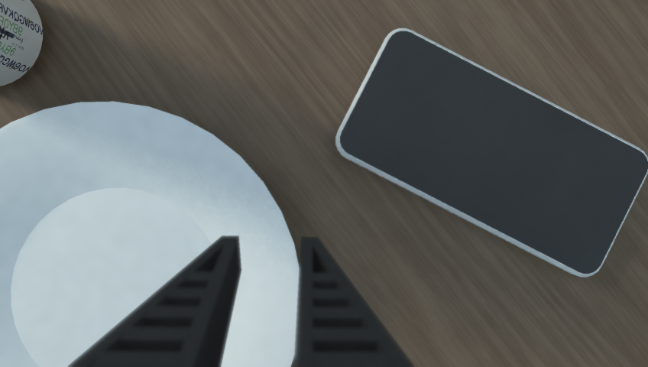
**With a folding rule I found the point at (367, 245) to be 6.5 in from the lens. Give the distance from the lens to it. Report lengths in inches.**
6.5 in

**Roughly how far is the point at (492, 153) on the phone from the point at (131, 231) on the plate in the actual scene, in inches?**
5.8 in

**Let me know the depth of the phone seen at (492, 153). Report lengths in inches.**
6.3 in

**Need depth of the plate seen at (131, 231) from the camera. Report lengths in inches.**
6.3 in

